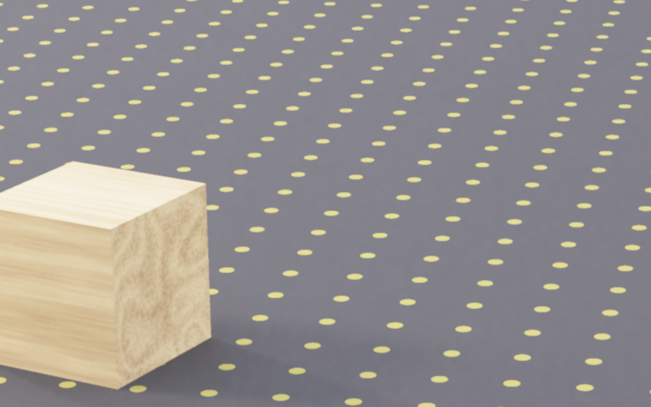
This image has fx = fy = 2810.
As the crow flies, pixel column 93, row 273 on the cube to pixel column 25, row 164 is 192 mm.
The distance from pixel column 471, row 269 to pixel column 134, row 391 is 121 mm.
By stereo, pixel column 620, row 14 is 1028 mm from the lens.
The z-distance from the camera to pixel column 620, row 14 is 1028 mm.
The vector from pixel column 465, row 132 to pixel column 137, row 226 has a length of 228 mm.
